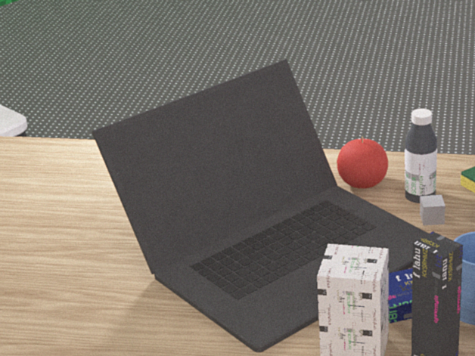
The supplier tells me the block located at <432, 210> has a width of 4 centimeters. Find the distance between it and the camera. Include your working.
Actual span ≈ 4.0 cm (given)
Opposite edges: (420, 210), (444, 210)
Span in the image = 444 − 420 = 24 px
Focal length ≈ 1050 px
Depth = focal length × actual span ÷ span in the image = 1050 × 4.0 ÷ 24 = 175.0 cm
